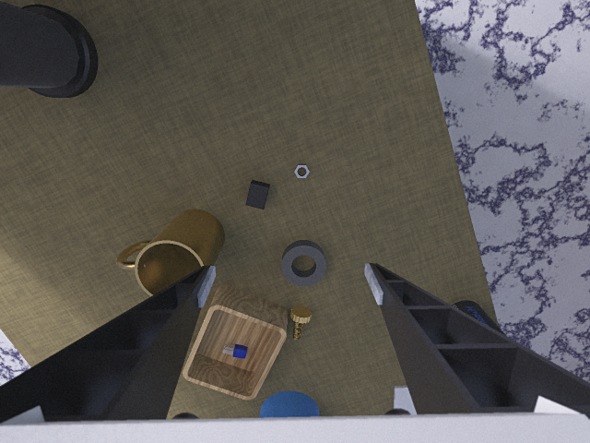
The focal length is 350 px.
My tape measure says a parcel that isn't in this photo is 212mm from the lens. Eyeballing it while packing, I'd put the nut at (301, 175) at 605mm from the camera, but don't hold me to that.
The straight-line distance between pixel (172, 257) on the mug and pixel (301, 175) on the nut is 191mm.
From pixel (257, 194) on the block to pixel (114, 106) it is 192mm.
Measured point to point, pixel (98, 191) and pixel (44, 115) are 101mm apart.
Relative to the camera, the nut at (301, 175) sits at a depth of 426mm.
